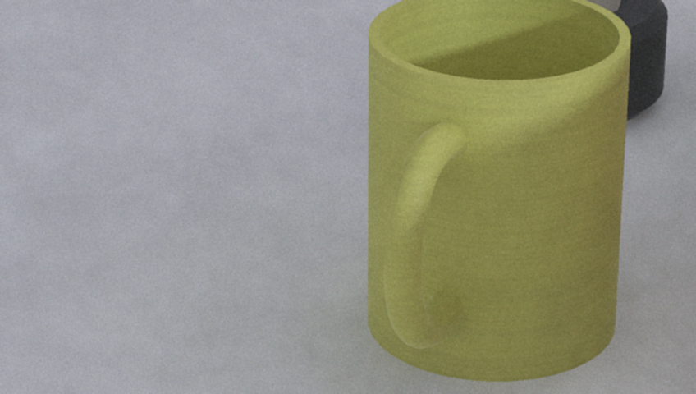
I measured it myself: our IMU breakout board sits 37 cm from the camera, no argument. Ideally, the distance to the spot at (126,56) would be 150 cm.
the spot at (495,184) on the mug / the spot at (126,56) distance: 27.3 cm
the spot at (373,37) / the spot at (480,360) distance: 9.5 cm
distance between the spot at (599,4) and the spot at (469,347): 19.5 cm
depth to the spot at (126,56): 89.7 cm
